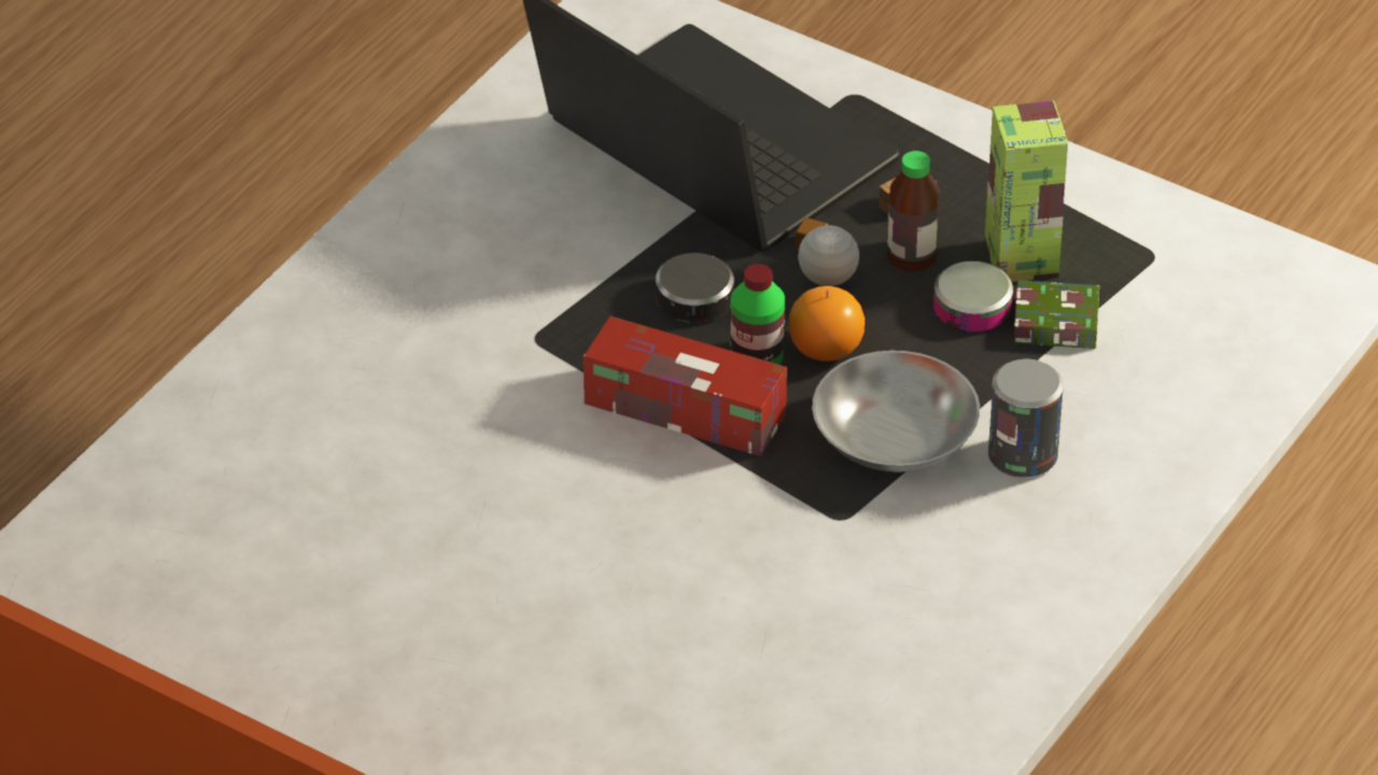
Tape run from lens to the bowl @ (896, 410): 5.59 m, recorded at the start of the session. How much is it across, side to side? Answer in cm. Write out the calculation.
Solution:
Distance from the camera = 559.0 cm (as stated)
Opposite edges: (813, 411), (979, 411)
Size in pixels = 979 - 813 = 166 px
Focal length ≈ 4860 px
Actual size = distance from the camera * size in pixels / focal length = 559.0 * 166 / 4860 = 19.1 cm
